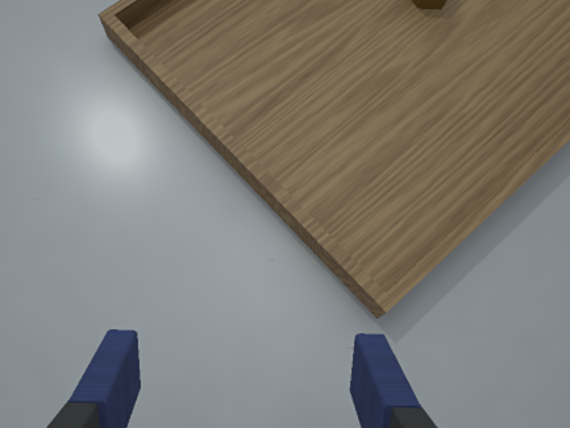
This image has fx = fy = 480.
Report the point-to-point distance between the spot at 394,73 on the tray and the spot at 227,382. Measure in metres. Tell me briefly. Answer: About 0.205 metres, straight-line.
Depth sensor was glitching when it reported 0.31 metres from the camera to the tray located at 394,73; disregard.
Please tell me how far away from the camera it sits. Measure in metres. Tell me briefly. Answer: Around 0.303 metres.
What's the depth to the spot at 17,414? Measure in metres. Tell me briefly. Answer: I'd say 0.223 metres.
